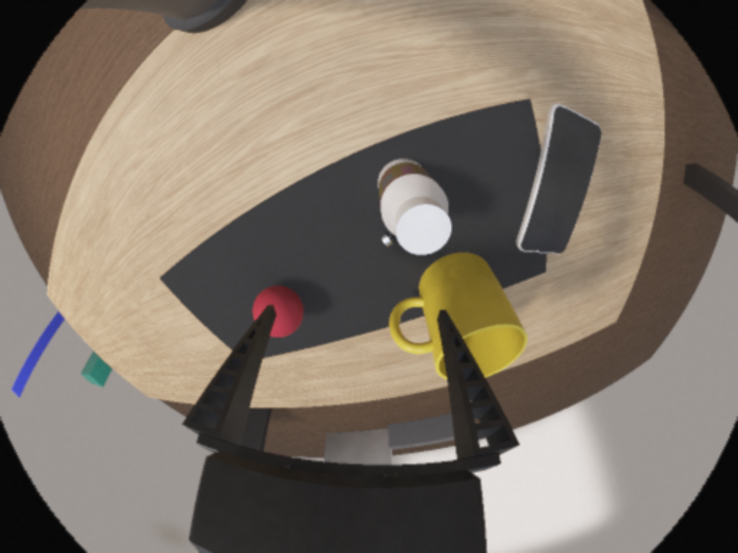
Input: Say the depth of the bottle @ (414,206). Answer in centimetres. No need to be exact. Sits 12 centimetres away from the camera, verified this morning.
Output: 12 centimetres
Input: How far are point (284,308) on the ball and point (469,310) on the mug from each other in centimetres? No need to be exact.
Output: 17 centimetres
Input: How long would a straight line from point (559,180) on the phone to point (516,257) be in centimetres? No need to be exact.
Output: 10 centimetres
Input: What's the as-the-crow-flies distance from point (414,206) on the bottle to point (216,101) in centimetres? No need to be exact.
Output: 20 centimetres
